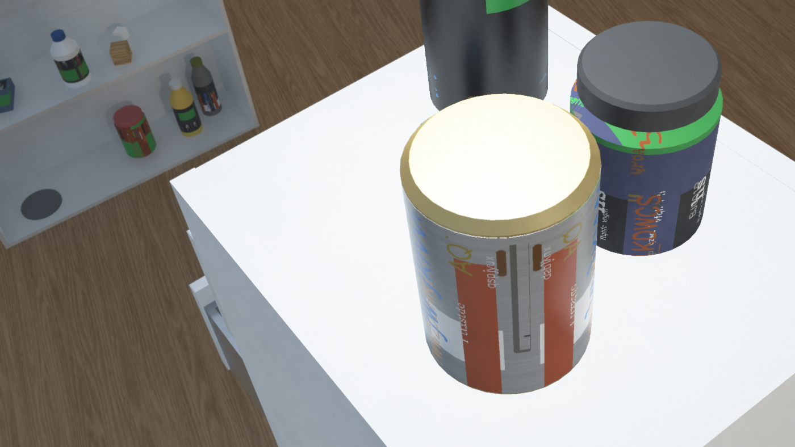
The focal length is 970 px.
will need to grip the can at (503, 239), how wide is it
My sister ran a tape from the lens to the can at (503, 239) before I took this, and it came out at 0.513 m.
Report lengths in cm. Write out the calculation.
Distance = 51.3 cm (your figure)
Endpoints: (410, 244), (595, 244)
Size in the image = 595 - 410 = 185 px
True size = distance · size in the image / focal length = 51.3 · 185 / 970 = 9.8 cm
